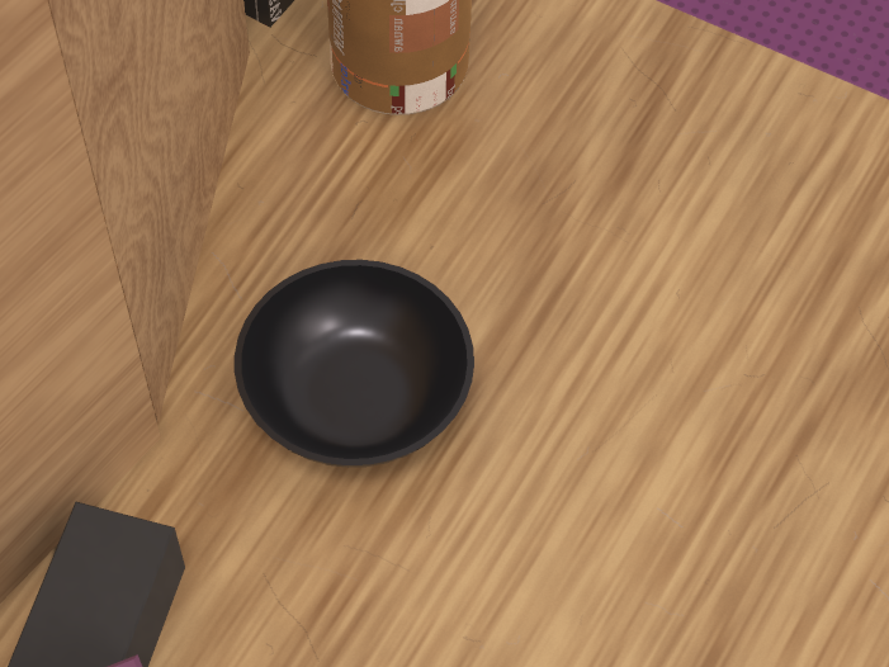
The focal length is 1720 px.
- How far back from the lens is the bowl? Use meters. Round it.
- 0.75 m
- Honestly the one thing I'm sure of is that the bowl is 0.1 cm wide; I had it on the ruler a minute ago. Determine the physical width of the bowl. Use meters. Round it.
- It looks closer to 0.1 m, so I'd double-check that 0.1 cm.
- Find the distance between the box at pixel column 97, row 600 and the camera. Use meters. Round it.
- 0.67 m
